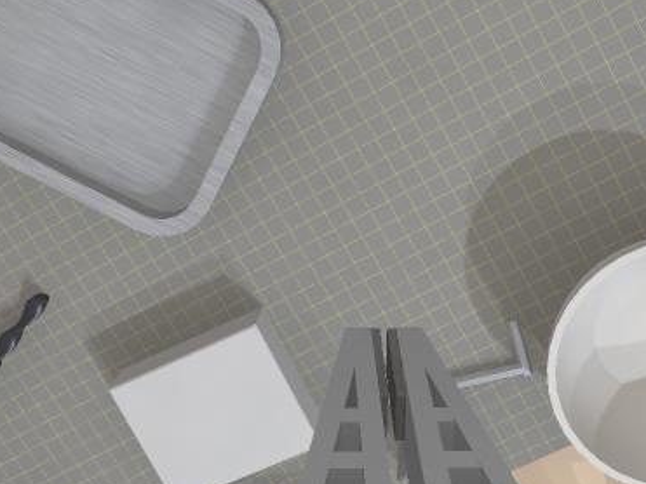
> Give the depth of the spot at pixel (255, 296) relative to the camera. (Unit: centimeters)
approx. 40 centimeters
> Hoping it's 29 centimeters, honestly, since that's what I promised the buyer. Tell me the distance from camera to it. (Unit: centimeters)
approx. 40 centimeters
